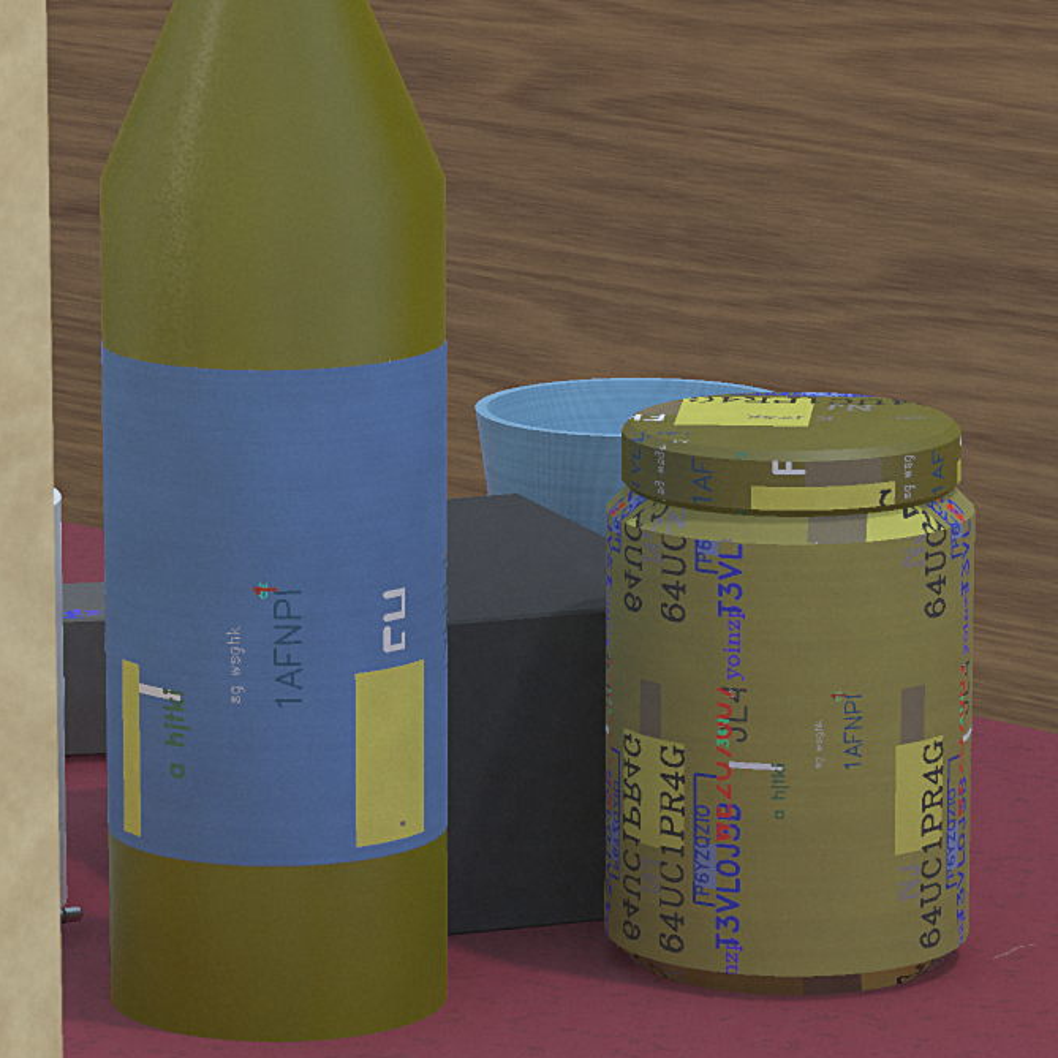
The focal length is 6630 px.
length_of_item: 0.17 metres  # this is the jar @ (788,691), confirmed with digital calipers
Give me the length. Using the given value, 0.17 metres.
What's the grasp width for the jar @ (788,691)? 0.1 metres
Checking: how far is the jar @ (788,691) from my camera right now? Depth: 1.79 metres.
